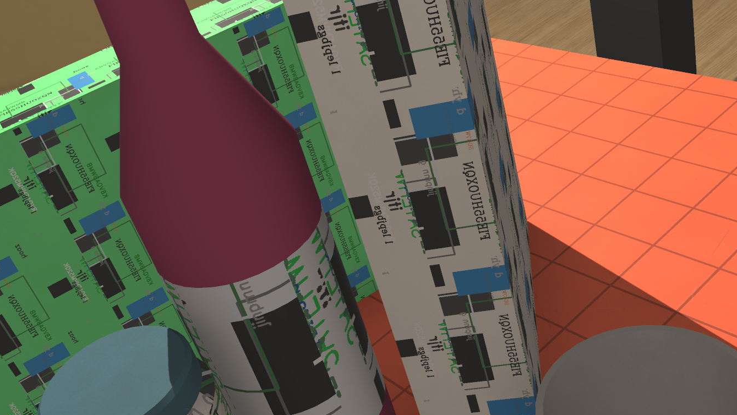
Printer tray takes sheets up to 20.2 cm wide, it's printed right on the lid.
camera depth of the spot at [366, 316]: 53.6 cm.
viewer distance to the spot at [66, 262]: 44 cm.
